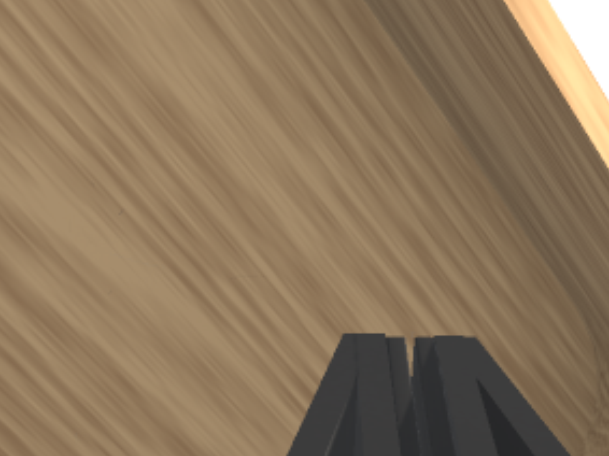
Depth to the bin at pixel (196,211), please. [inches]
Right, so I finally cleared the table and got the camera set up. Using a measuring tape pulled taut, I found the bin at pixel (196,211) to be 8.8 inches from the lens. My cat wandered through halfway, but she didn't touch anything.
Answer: 8.8
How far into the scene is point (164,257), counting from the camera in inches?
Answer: 8.8
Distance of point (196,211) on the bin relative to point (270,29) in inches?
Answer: 1.6
